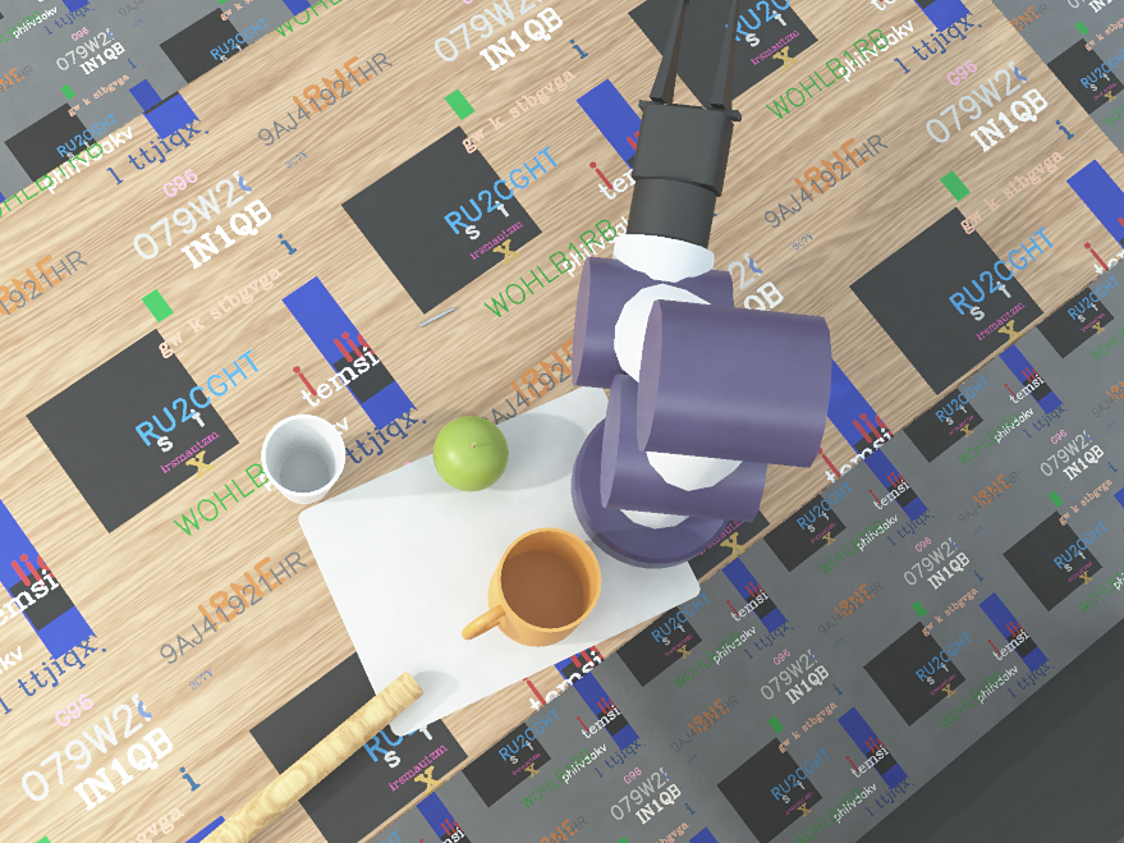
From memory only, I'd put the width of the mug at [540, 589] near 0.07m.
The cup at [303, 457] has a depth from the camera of 1.72m.
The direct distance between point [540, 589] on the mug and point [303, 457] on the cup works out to 0.24m.
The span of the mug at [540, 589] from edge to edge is 0.09m.
